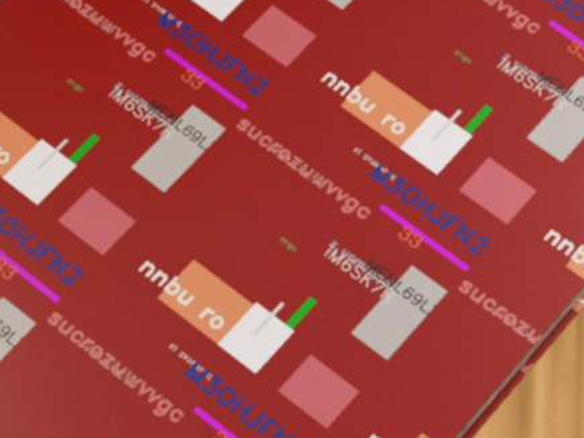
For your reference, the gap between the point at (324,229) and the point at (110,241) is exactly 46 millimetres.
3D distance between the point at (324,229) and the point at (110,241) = 46 millimetres
